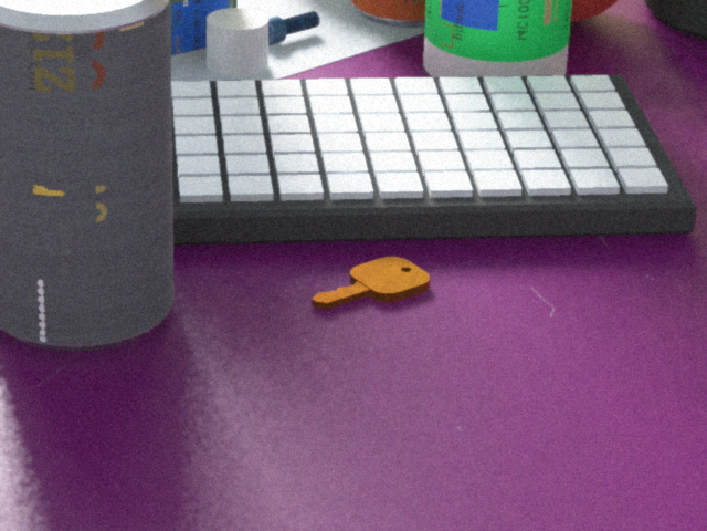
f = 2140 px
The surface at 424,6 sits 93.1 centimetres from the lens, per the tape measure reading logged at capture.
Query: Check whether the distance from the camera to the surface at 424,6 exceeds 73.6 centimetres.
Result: Yes
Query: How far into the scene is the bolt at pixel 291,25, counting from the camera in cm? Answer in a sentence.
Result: The camera sees the bolt at pixel 291,25 at a depth of 91.7 centimetres.
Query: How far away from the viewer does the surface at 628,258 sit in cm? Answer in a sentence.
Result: The depth of the surface at 628,258 is 74.8 centimetres.
